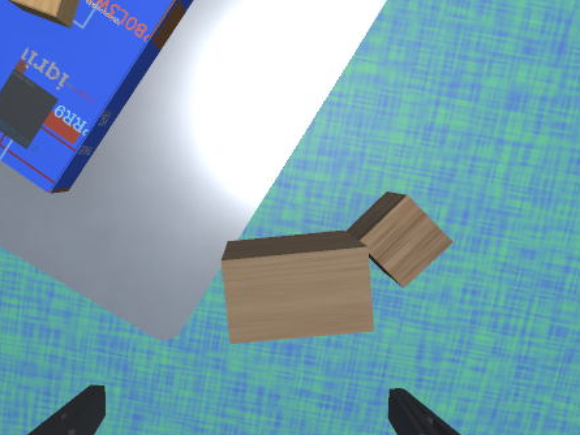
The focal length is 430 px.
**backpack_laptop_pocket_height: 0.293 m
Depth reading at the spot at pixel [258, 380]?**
0.338 m, roughly.

